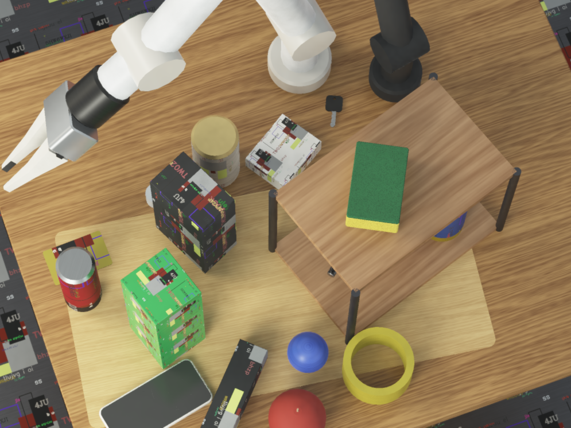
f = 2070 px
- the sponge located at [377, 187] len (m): 0.11
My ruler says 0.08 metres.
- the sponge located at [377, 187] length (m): 0.08
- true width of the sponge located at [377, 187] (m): 0.05
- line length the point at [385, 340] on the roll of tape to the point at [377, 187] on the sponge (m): 0.2
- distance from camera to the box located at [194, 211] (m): 1.97
